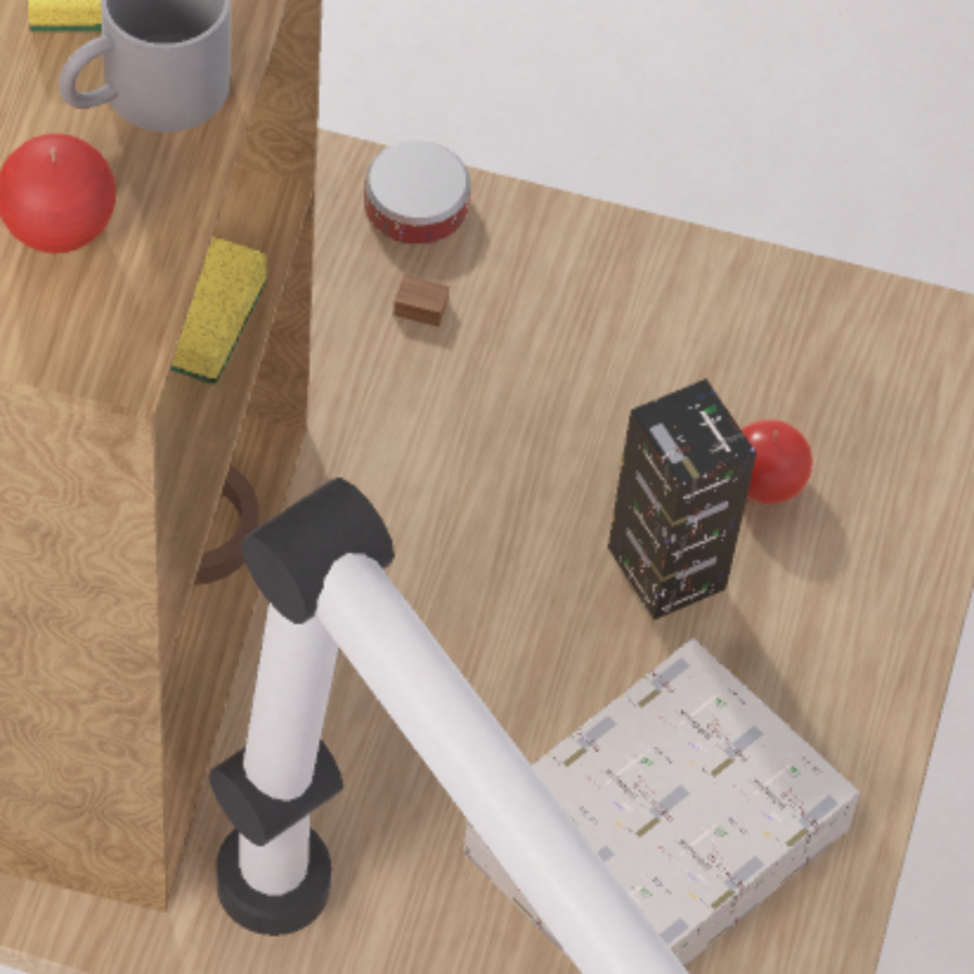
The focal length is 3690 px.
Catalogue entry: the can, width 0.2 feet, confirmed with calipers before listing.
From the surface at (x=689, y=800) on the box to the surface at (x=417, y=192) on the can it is 1.4 feet.
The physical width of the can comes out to 0.2 feet.
